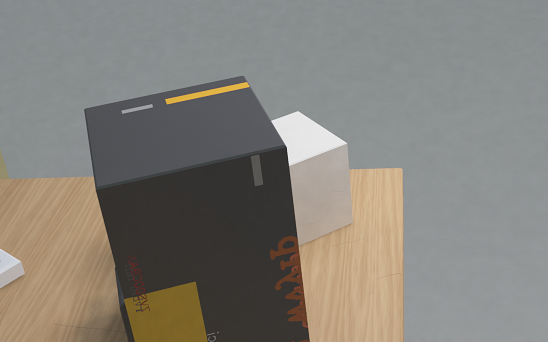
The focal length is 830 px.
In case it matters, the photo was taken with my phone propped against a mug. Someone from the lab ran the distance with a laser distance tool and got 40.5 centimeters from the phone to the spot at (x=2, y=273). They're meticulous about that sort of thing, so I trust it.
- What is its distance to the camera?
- 40.5 centimeters.
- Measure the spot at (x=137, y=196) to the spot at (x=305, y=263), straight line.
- 18.5 centimeters.
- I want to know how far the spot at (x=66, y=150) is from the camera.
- 197.6 centimeters.
